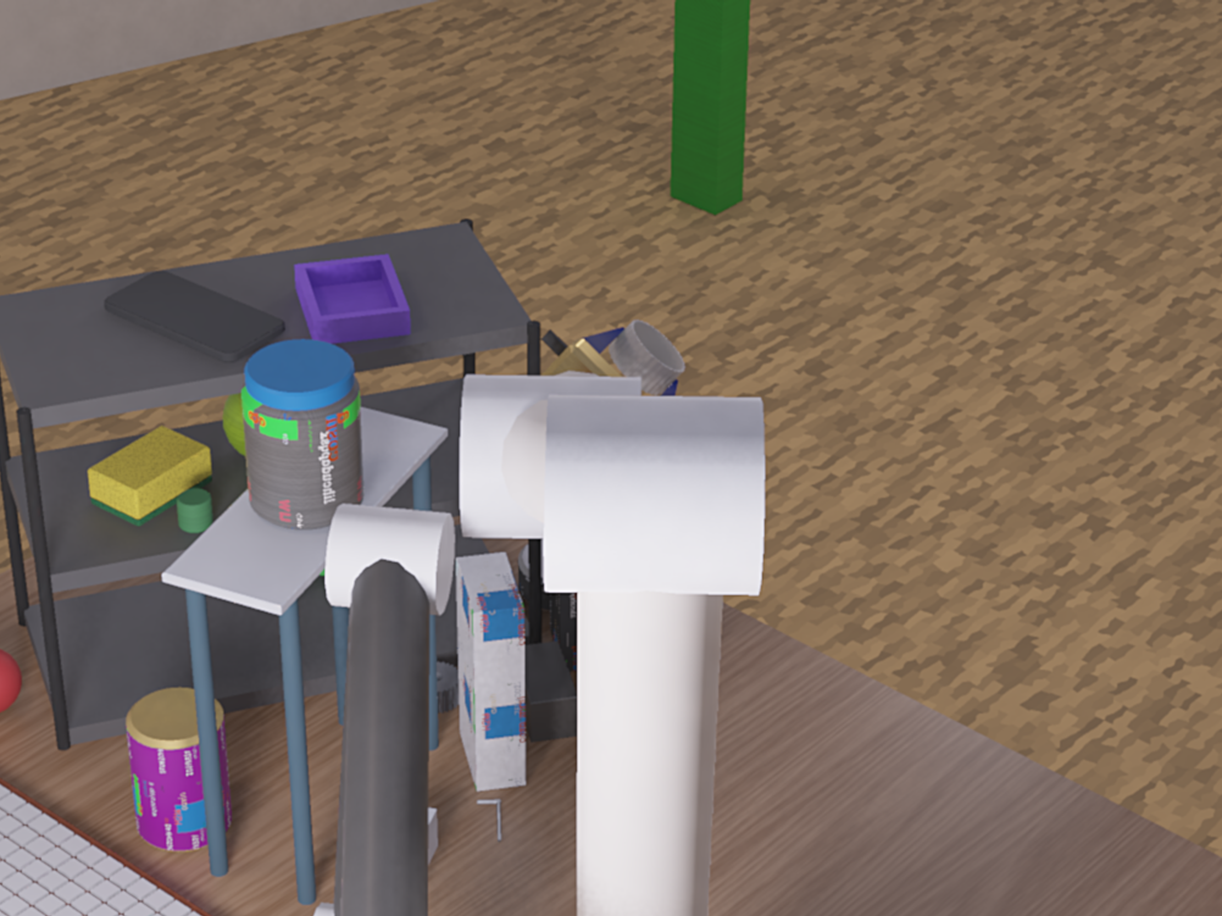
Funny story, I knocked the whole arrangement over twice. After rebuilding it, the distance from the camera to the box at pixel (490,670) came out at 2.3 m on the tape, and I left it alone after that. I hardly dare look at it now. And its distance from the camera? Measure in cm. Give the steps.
Depth = 230.0 cm (your figure)
There's nothing to calculate: the depth is 230.0 cm.
